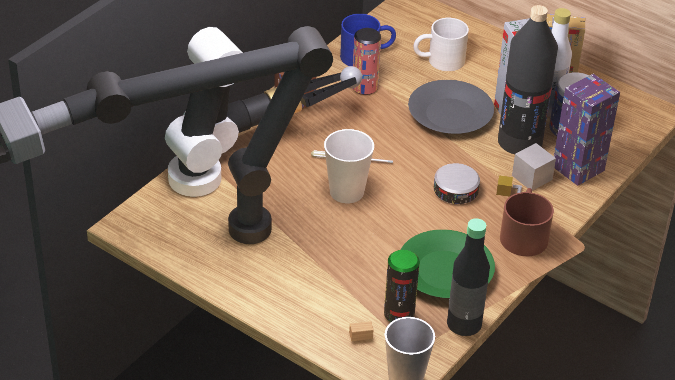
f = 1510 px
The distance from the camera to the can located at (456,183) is 2.8 m.
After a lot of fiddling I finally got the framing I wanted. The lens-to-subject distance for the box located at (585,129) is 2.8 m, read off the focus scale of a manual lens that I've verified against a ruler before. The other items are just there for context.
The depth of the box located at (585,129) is 2.8 m.
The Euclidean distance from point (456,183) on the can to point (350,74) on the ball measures 0.31 m.
